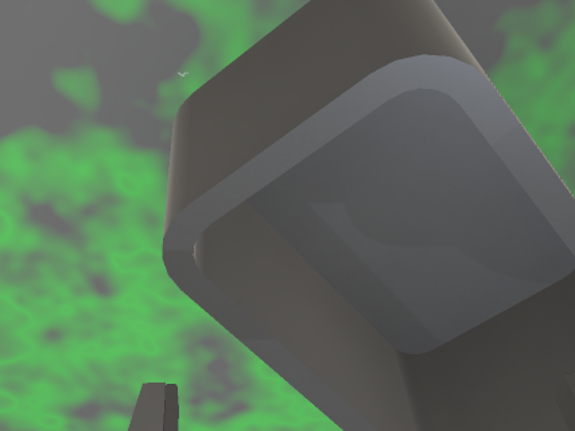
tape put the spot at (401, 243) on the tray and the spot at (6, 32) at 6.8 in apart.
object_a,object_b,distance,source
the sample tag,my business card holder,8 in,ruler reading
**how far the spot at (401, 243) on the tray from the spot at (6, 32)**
6.8 in

